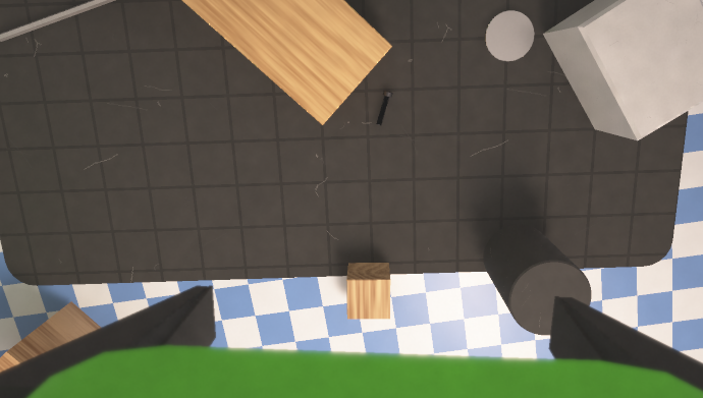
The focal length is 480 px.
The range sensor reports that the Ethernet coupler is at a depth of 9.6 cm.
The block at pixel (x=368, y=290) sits 24.4 cm from the camera.
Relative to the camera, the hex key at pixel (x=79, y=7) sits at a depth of 23.2 cm.
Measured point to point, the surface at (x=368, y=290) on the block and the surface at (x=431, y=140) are 8.2 cm apart.
